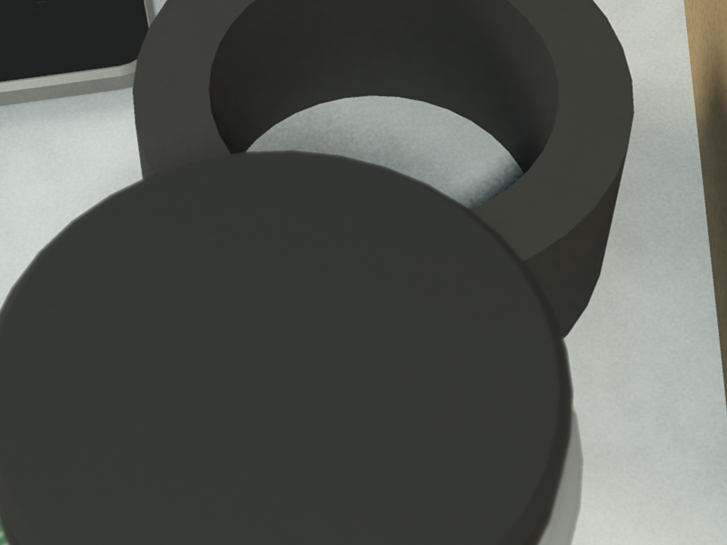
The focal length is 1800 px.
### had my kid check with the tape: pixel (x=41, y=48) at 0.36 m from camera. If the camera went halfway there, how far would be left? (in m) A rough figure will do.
0.18 m

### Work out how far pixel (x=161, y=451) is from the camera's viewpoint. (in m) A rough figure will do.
0.18 m

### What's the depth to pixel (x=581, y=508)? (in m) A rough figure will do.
0.31 m

